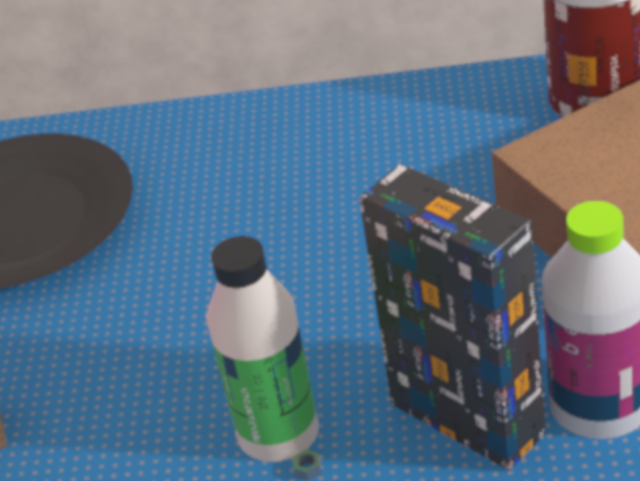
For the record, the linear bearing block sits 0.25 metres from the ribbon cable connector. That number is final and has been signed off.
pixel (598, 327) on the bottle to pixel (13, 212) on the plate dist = 0.5 metres
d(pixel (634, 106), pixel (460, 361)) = 0.29 metres
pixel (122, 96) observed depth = 1.69 metres
